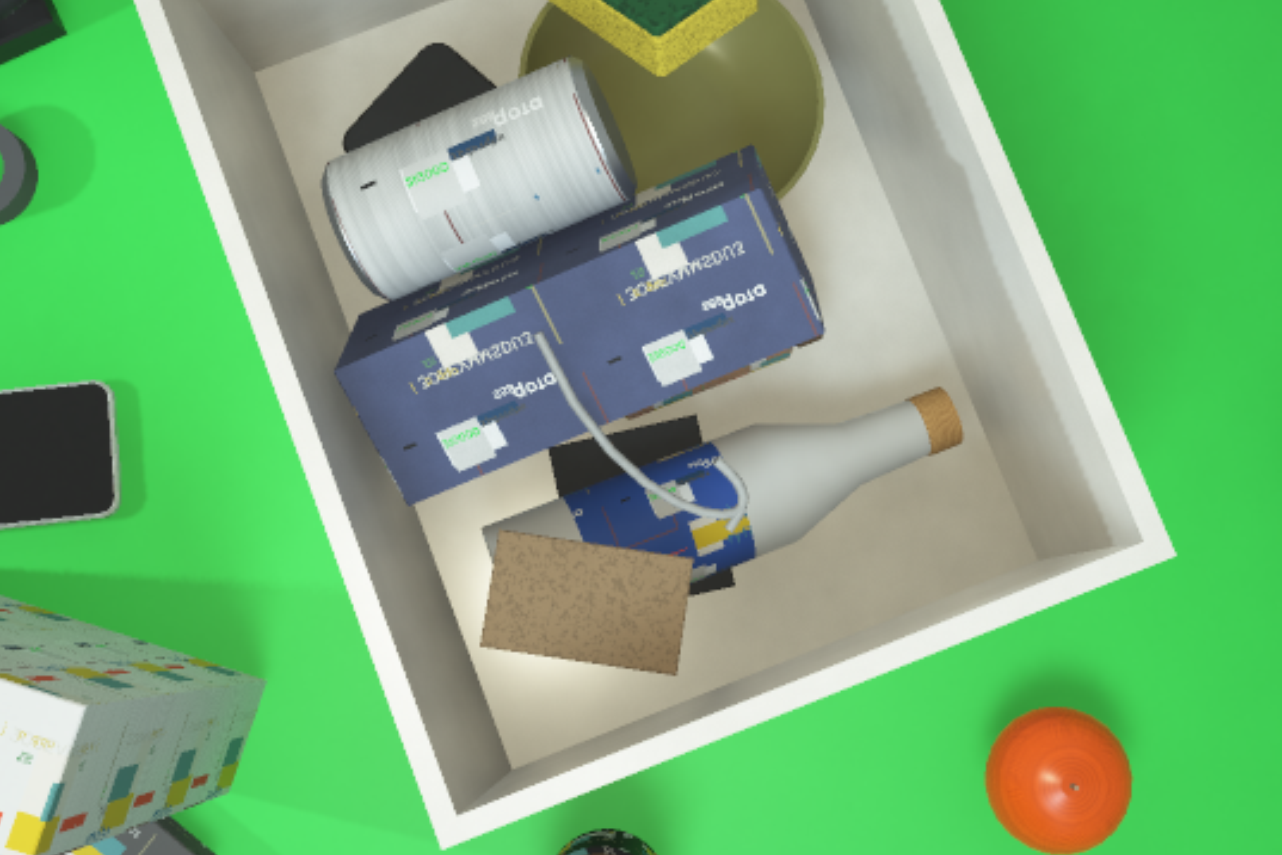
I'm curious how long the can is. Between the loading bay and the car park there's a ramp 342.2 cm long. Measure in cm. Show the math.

Depth ≈ 75.9 cm
Edges: (337, 240), (614, 121)
Span in pixels = √((614 - 337)² + (240 - 121)²) = 301 px
Focal length ≈ 1830 px
Real span = depth · span in pixels / focal length = 75.9 · 301 / 1830 = 12.5 cm
